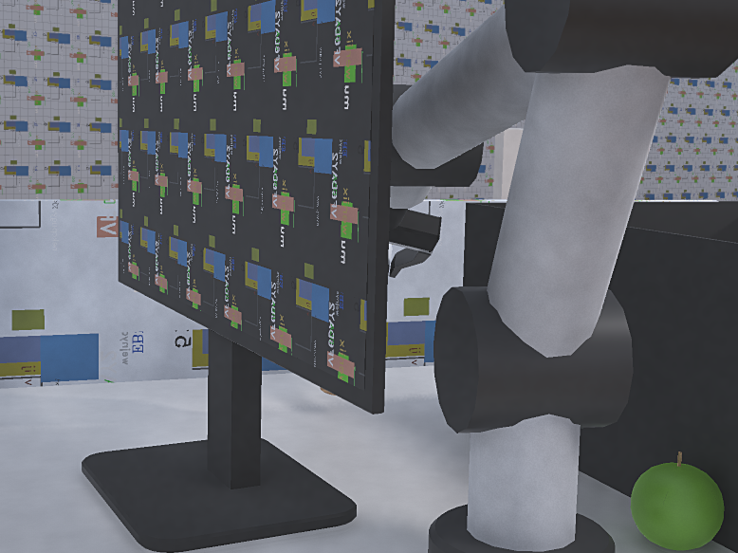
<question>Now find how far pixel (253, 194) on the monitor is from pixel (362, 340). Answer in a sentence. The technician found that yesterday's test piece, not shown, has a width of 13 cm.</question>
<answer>The straight-line distance between pixel (253, 194) on the monitor and pixel (362, 340) is 18 cm.</answer>
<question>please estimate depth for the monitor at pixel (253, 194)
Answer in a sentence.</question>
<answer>Relative to the camera, the monitor at pixel (253, 194) sits at a depth of 75 cm.</answer>
